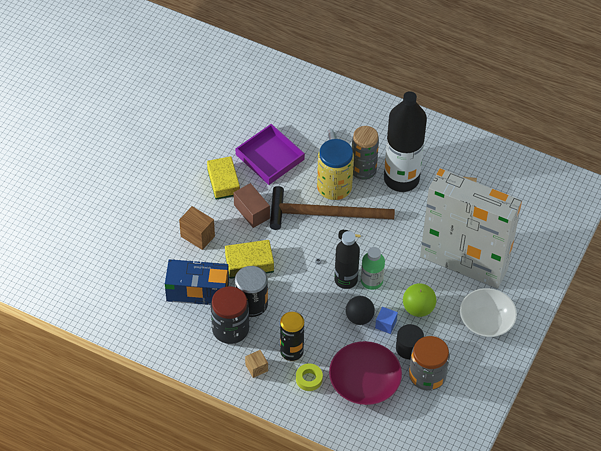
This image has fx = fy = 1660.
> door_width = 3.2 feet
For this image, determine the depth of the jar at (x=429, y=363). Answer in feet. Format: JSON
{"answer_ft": 11.9}
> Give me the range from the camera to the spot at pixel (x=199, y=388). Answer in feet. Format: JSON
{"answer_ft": 12.2}
